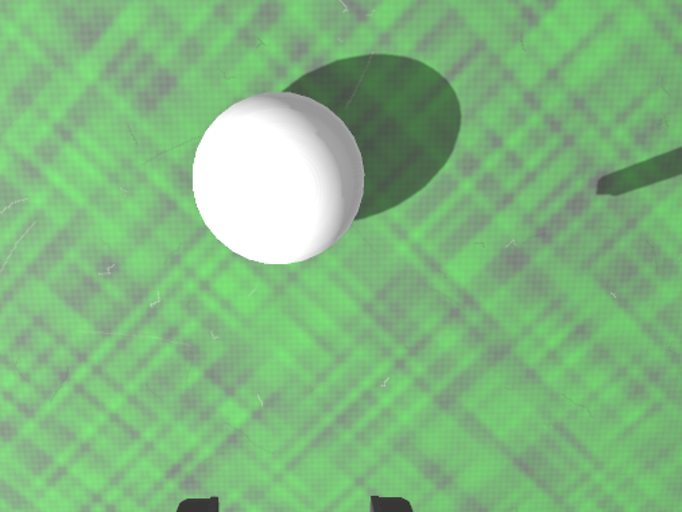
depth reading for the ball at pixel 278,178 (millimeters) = 158
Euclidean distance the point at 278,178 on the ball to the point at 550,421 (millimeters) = 122
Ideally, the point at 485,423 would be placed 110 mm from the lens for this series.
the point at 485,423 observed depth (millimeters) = 222
